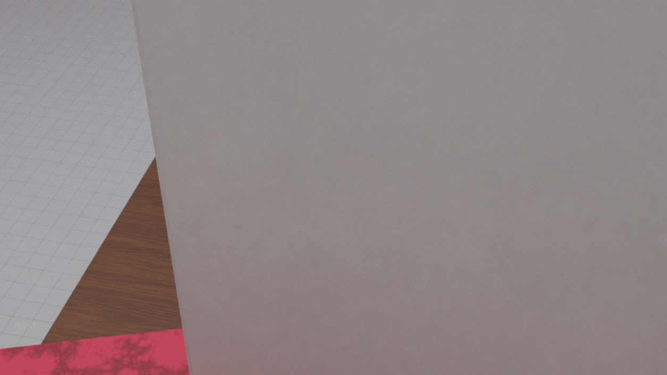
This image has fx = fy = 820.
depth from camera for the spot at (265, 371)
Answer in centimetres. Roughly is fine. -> Roughly 48 cm
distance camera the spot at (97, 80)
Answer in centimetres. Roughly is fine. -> Roughly 203 cm
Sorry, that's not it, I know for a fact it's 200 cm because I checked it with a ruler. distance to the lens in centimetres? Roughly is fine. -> 200 cm
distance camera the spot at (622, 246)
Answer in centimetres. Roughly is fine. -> Roughly 37 cm
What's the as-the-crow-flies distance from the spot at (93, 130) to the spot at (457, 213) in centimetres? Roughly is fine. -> Roughly 159 cm
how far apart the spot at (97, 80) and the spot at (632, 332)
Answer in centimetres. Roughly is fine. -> Roughly 178 cm
